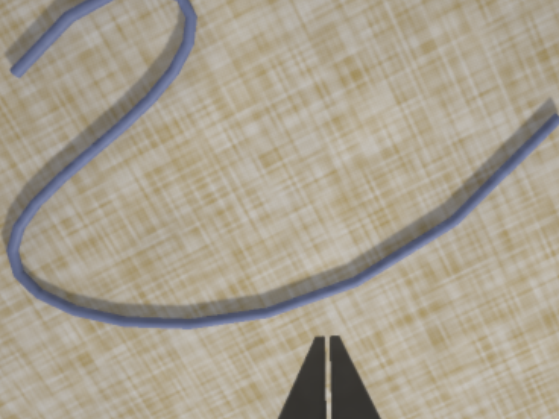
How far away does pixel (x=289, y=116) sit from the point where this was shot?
22.6cm
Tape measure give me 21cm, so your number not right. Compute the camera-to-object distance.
21cm
